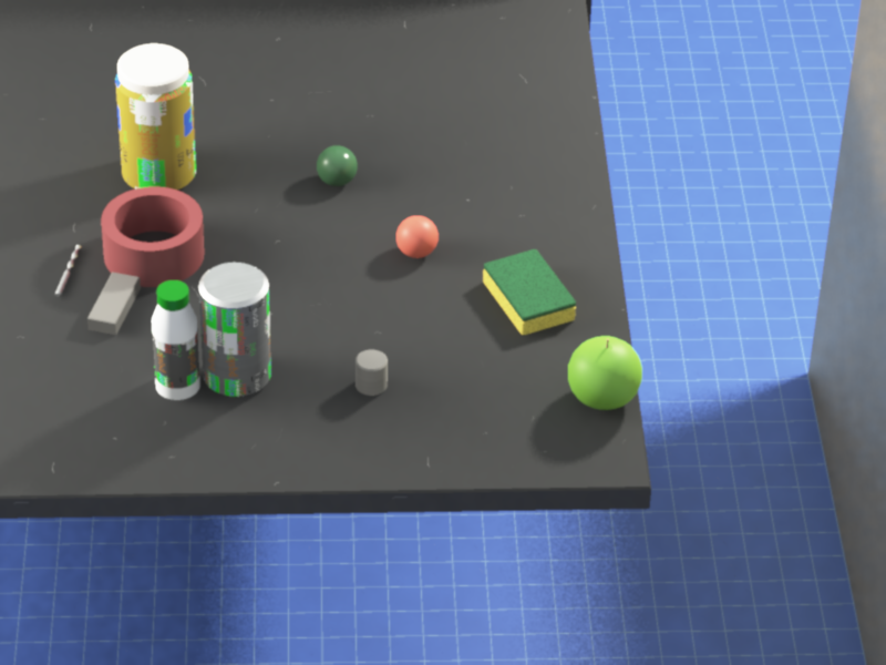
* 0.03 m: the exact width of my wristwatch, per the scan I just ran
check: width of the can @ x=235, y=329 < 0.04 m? nope
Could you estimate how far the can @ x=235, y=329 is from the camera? approximately 2.71 m
